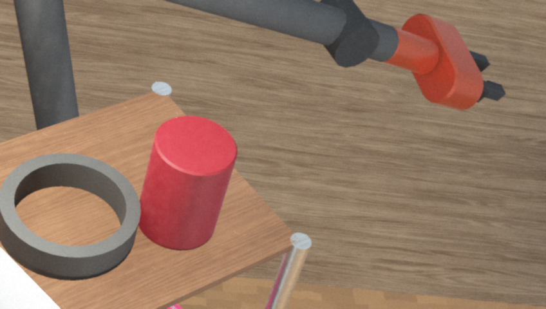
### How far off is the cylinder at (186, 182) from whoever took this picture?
31.9 inches

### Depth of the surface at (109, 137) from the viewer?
36.3 inches

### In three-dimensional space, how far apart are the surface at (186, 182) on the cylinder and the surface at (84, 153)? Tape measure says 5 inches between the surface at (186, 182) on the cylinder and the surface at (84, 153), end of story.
5 inches

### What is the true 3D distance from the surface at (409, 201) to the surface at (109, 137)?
76.3 inches

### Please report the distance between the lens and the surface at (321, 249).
103.9 inches

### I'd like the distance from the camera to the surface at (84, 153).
35.8 inches

